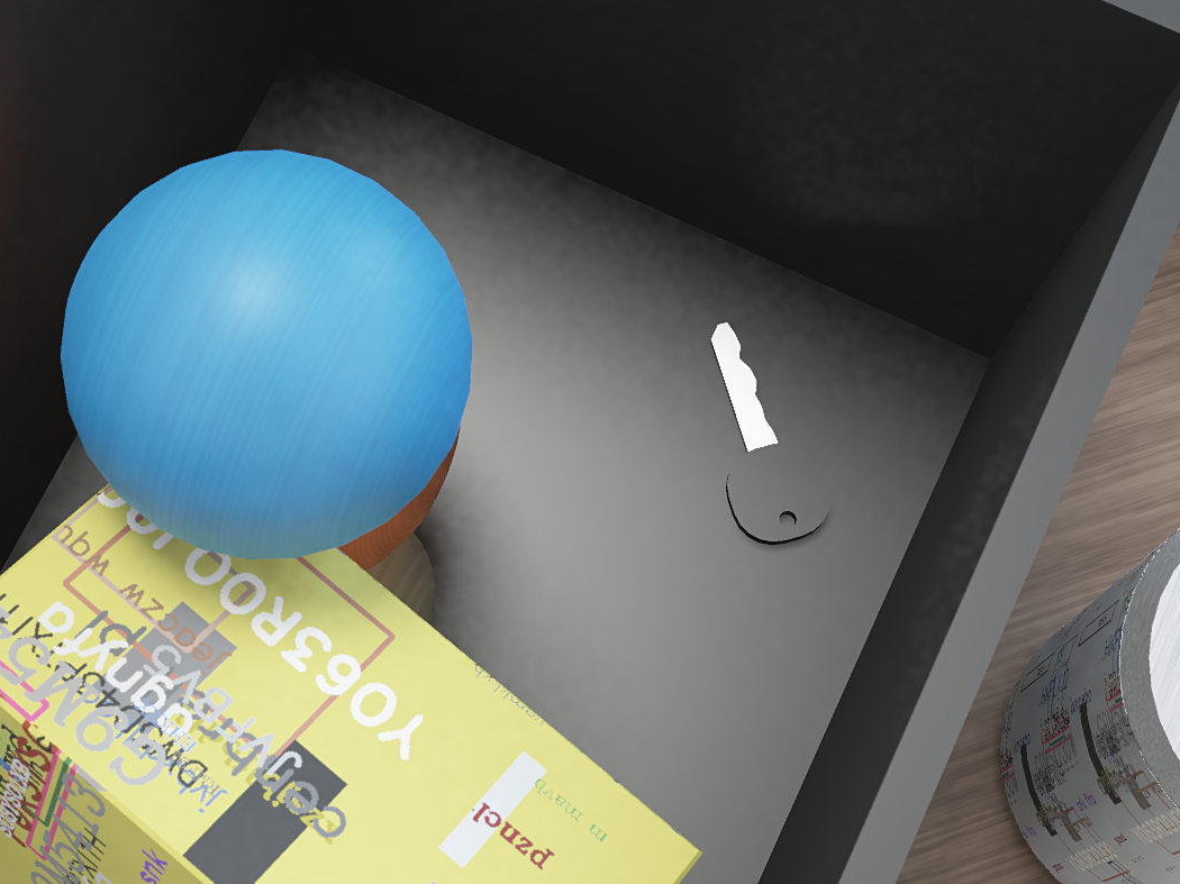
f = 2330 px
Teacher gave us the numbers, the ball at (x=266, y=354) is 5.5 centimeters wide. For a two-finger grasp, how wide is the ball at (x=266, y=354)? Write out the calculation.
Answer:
Actual size ~ 5.5 cm (as stated)
Answer: 5.5 cm
